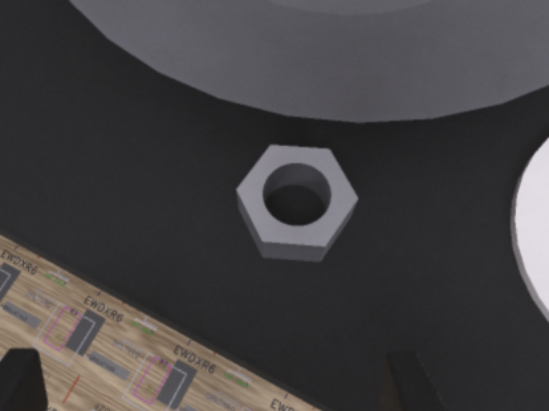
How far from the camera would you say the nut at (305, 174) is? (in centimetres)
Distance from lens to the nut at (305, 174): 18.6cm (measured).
18.6 centimeters

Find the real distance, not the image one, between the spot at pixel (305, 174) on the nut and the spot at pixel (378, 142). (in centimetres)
3.3 centimeters

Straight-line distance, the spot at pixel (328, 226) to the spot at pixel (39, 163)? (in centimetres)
10.4 centimeters

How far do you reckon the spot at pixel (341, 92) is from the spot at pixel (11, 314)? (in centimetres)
98.9 centimeters

